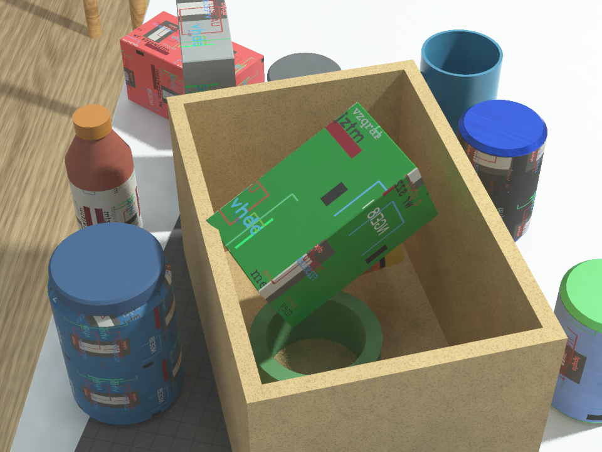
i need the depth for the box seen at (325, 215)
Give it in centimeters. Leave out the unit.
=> 71.3
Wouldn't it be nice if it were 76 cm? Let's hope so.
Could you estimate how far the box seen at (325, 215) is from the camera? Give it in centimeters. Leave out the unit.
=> 71.3
